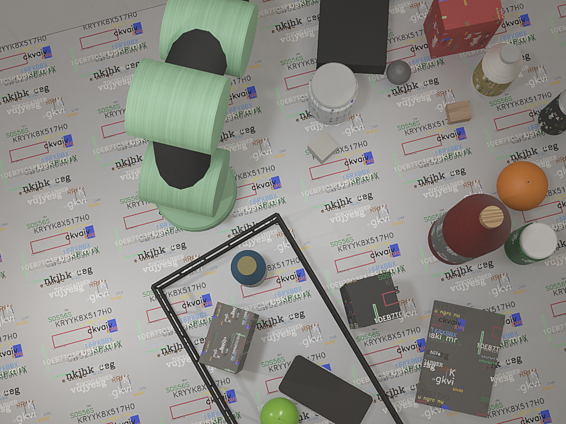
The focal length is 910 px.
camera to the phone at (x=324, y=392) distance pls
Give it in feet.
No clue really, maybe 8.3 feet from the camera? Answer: approx. 5 feet
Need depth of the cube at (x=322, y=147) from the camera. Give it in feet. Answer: approx. 5.1 feet
